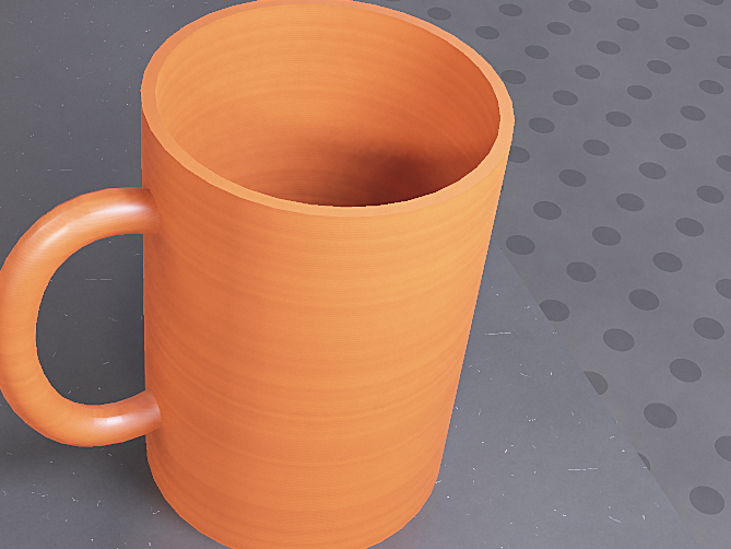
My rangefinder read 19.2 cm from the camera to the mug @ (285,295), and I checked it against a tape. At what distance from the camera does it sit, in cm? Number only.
19.2
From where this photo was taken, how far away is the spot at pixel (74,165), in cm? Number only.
31
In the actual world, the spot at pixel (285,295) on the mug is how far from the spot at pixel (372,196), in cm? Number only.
5.9
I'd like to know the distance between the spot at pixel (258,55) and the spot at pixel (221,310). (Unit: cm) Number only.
5
